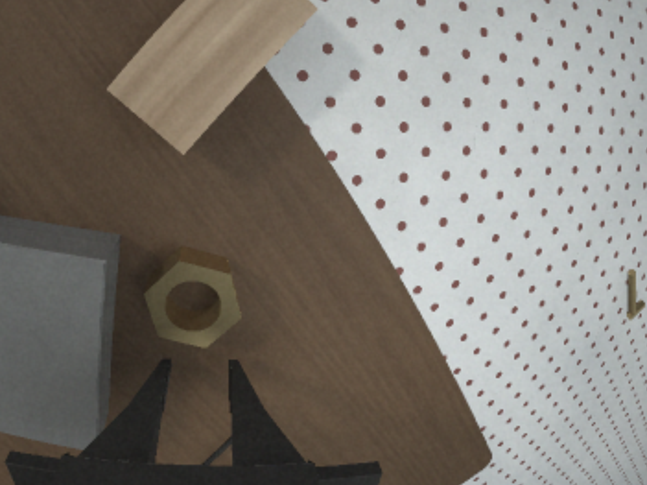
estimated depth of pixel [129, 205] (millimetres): 153
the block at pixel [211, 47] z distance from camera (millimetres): 124
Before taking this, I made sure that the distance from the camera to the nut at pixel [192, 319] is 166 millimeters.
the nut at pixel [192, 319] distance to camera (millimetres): 166
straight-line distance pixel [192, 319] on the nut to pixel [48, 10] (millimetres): 131
